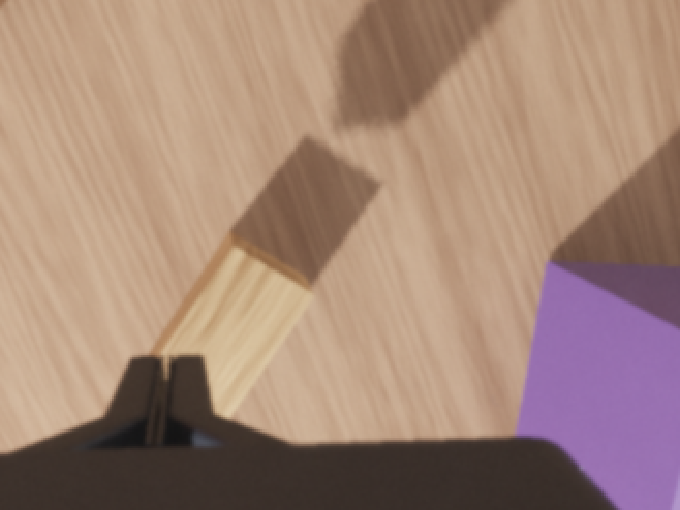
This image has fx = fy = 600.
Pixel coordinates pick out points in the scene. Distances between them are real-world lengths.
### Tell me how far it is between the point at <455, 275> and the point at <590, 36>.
67 millimetres

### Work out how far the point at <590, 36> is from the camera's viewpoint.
155 millimetres

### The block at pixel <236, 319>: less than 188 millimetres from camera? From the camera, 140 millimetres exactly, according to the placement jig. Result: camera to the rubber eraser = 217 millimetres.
yes

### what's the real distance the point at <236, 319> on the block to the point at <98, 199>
45 millimetres

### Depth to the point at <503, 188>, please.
162 millimetres

